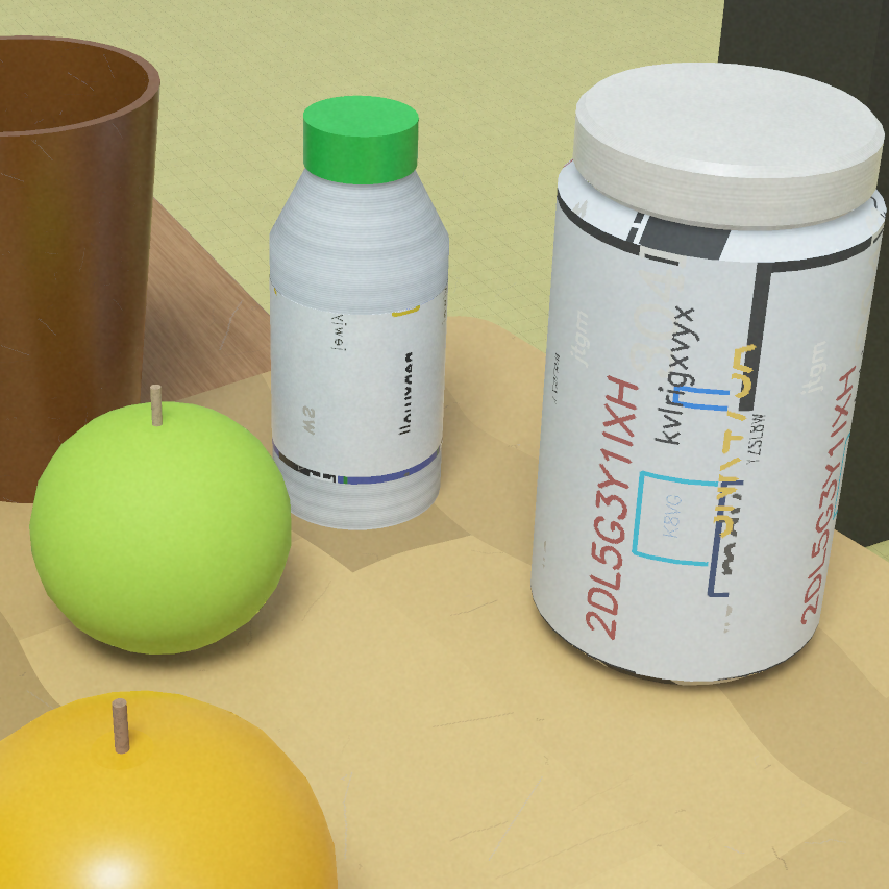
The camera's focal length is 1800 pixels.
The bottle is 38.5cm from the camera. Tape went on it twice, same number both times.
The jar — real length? roughly 12.4cm
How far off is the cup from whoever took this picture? roughly 37.9cm
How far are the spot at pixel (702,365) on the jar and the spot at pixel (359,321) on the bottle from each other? roughly 8.9cm
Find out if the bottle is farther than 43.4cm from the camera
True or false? false
